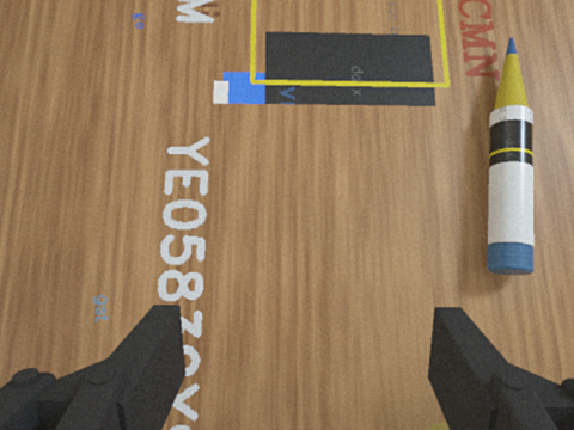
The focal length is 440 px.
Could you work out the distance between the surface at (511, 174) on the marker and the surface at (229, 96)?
Approx. 127 mm

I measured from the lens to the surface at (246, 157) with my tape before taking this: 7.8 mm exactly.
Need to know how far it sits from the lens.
That 7.8 mm doesn't fit this picture. I'd estimate 196 mm.

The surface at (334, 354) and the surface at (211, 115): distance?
Approx. 117 mm

